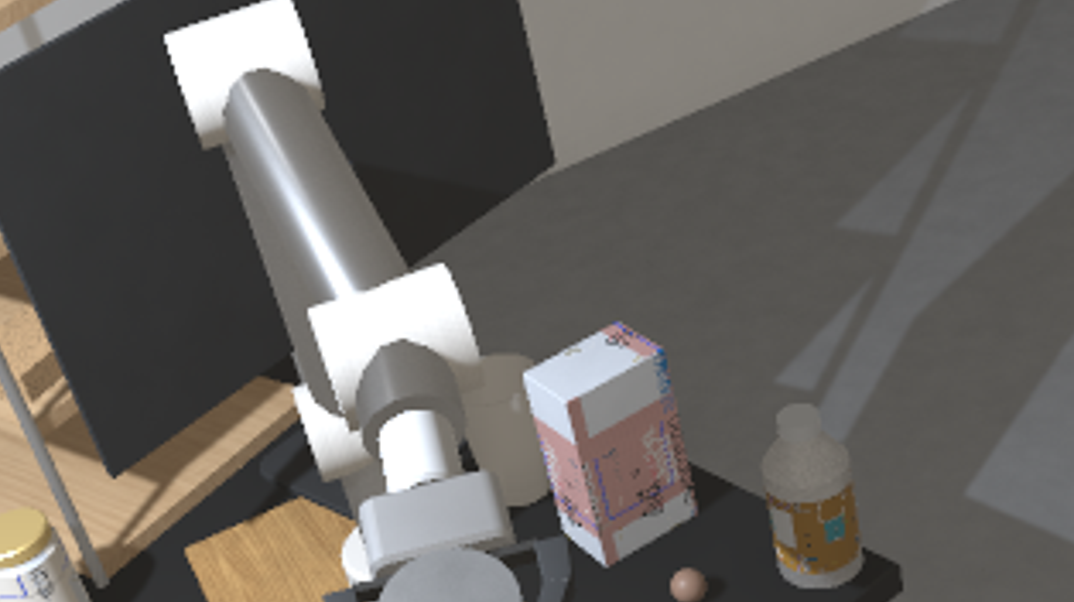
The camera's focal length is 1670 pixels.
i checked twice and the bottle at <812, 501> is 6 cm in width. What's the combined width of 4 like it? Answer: 24 cm
